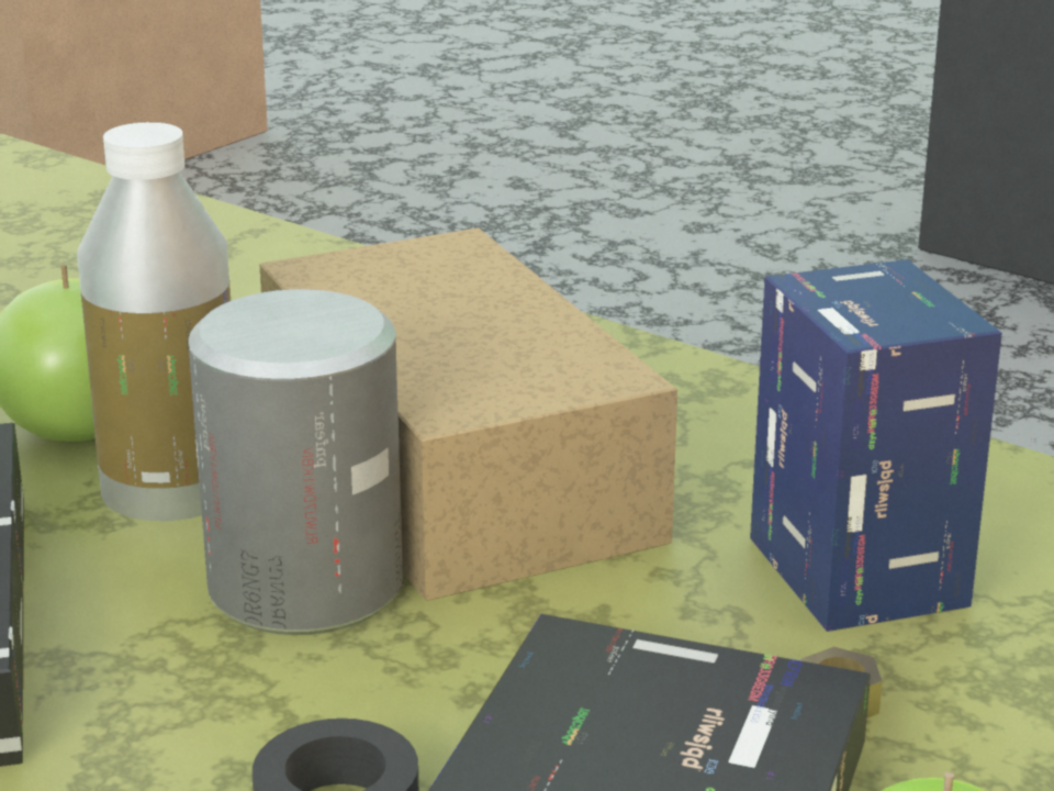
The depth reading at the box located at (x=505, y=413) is 75 centimeters.
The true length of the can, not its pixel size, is 13 centimeters.
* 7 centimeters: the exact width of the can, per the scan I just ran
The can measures 7 centimeters across.
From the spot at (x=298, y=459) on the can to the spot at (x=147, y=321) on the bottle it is 11 centimeters.
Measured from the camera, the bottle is 76 centimeters away.
